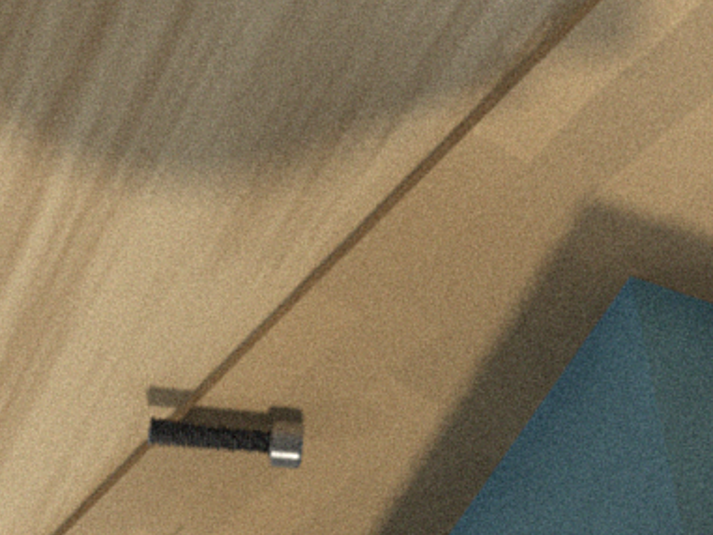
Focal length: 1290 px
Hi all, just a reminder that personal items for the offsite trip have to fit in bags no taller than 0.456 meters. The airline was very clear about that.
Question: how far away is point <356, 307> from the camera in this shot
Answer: In camera coordinates, point <356, 307> has a depth of 0.192 meters.

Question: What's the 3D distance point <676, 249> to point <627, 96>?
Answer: The vector from point <676, 249> to point <627, 96> has a length of 0.027 meters.

